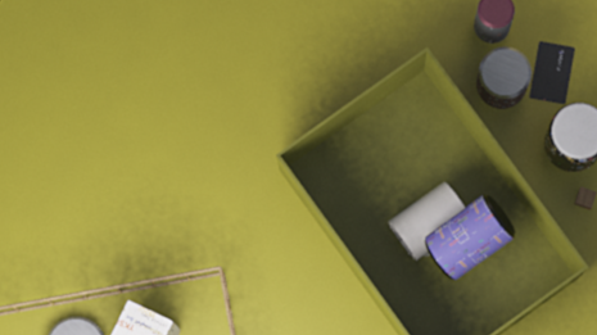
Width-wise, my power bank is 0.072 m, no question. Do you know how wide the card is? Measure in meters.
0.05 m
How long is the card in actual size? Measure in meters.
0.08 m
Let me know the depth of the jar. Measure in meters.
3.94 m
